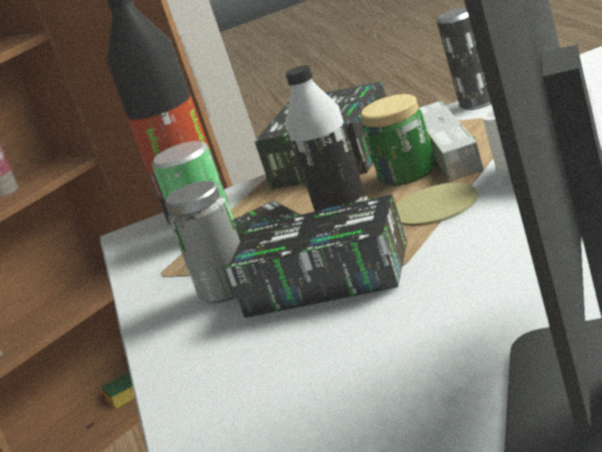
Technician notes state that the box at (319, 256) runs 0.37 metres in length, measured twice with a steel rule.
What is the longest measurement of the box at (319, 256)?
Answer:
0.37 metres
